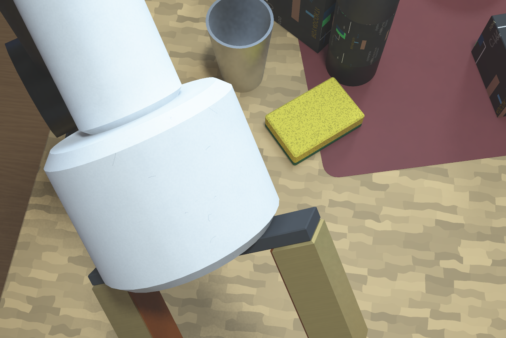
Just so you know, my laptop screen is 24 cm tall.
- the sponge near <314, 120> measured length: 9.5 cm
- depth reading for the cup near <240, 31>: 66 cm
